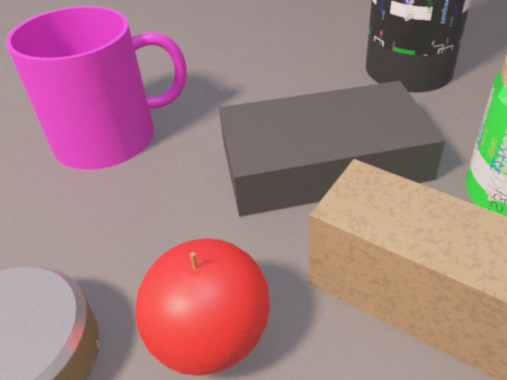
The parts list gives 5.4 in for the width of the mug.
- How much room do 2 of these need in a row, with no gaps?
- 10.8 in
